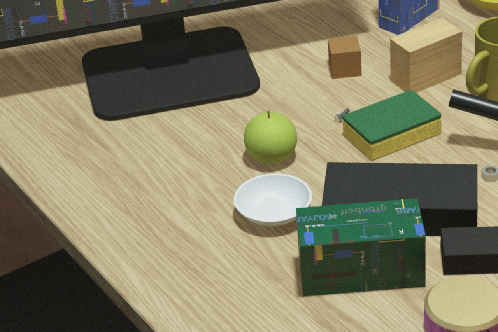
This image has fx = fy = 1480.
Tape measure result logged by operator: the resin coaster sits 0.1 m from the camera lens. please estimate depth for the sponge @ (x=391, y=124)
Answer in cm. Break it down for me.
Real size ≈ 11.1 cm
Opposite edges: (350, 140), (434, 107)
Size in the image = √((434 − 350)² + (140 − 107)²) = 90 px
Depth = focal length × real size ÷ size in the image = 1480 × 11.1 ÷ 90 = 182.5 cm
